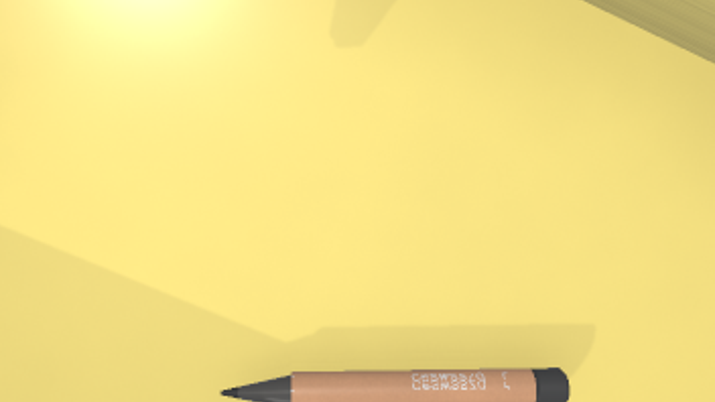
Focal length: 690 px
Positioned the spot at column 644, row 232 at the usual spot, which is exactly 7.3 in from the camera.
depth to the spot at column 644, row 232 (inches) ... 7.3
